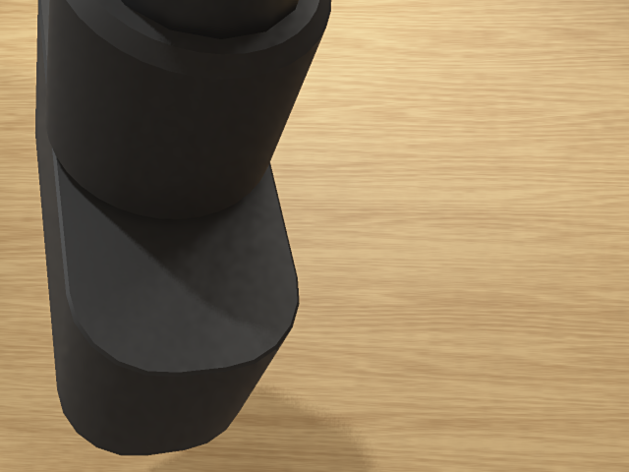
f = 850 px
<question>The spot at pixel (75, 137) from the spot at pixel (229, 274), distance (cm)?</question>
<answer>4.4</answer>
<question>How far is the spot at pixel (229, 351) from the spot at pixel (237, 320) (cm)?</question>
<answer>0.8</answer>
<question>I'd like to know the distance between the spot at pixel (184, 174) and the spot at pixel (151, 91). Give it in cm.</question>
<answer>2.5</answer>
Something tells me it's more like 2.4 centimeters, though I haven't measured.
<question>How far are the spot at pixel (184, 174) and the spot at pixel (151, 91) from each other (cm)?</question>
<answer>2.5</answer>
